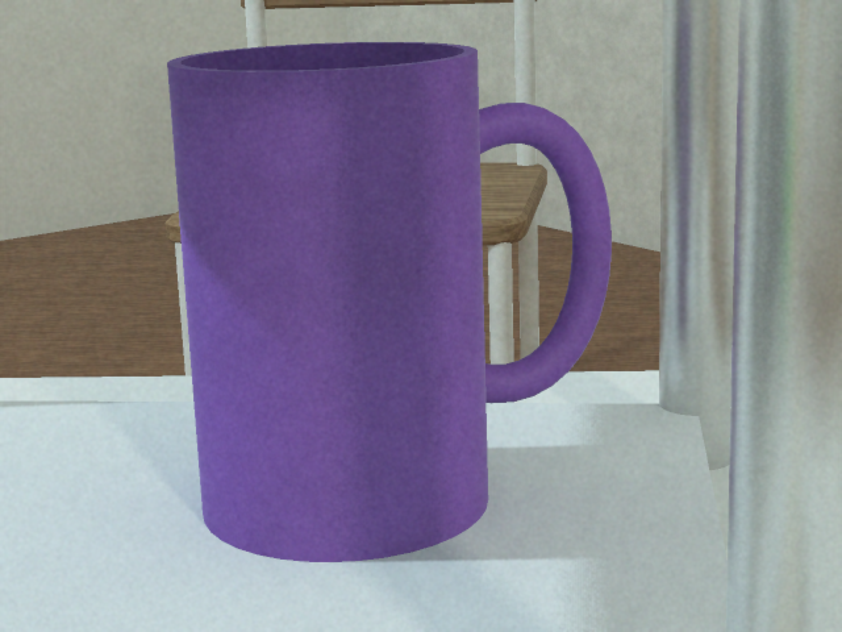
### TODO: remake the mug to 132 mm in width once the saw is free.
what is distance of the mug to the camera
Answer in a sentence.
The camera sees the mug at a depth of 320 mm.

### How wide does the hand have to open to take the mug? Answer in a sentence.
Edge to edge, the mug spans 107 mm.

